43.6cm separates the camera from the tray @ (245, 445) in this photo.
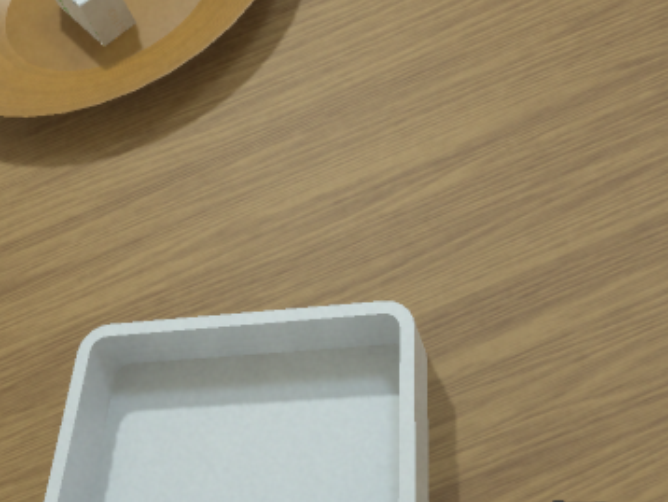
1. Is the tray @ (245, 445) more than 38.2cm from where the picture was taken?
yep
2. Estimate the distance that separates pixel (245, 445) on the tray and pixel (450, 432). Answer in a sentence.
I get 8.8cm.
